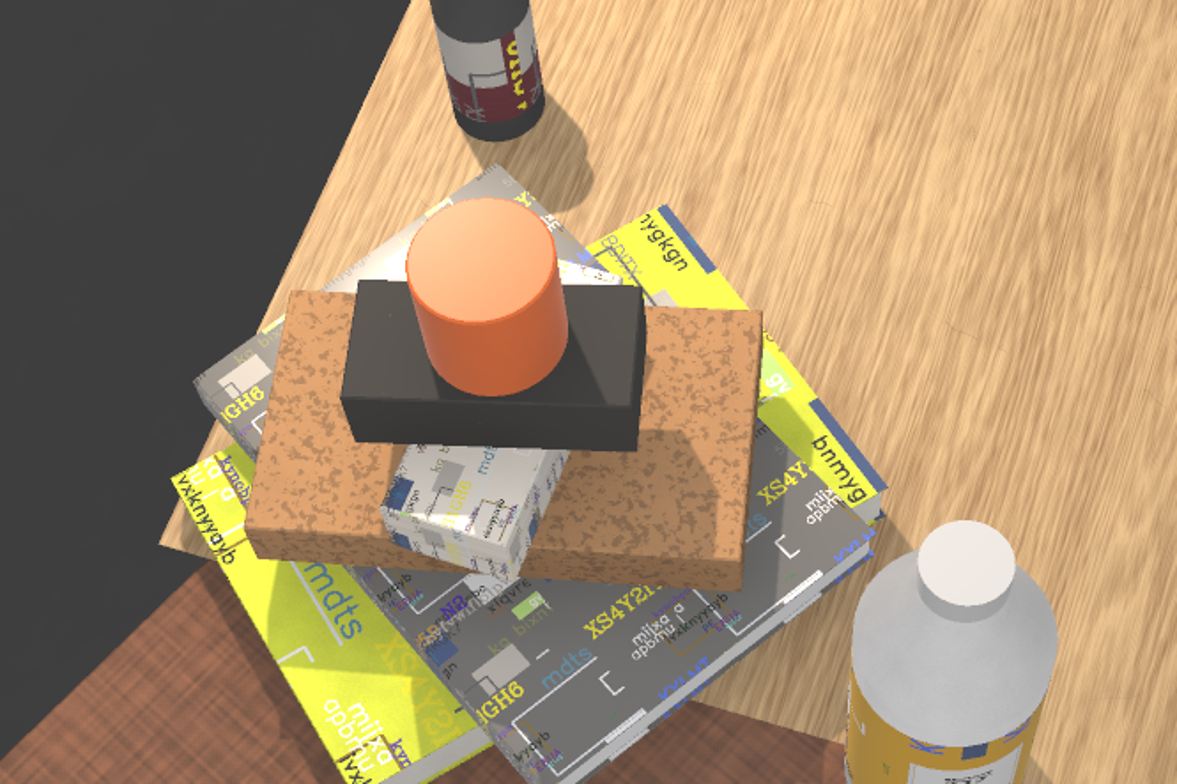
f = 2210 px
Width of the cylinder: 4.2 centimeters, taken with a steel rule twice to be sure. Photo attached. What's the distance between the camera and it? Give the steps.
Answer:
Physical span = 4.2 cm (as stated)
Opposite edges: (417, 314), (560, 279)
Apparent span = √((560 - 417)² + (314 - 279)²) = 147 px
Depth = focal length × physical span / apparent span = 2210 × 4.2 / 147 = 63.1 cm
